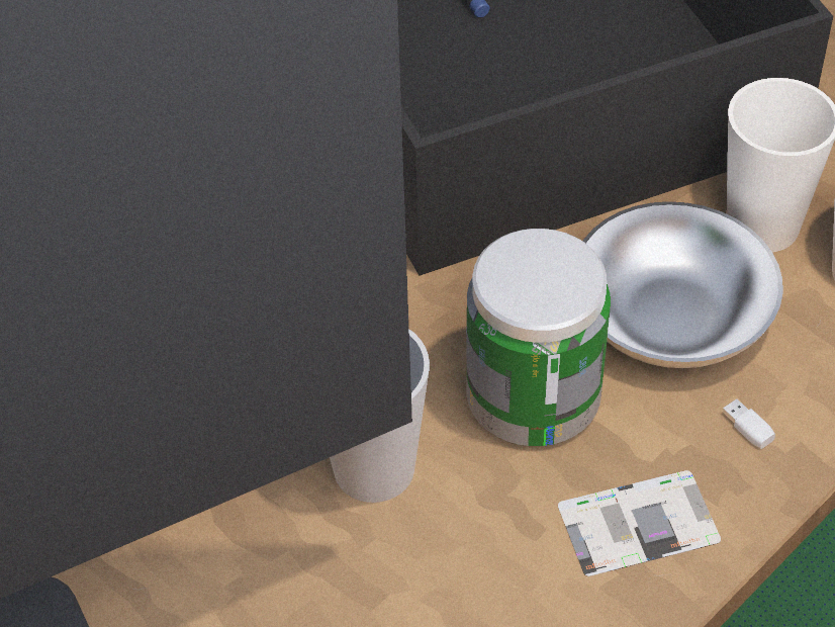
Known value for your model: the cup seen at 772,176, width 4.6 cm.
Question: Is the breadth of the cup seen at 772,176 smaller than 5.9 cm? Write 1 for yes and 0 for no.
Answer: 1

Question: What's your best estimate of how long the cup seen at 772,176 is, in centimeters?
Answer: ~7.2 cm

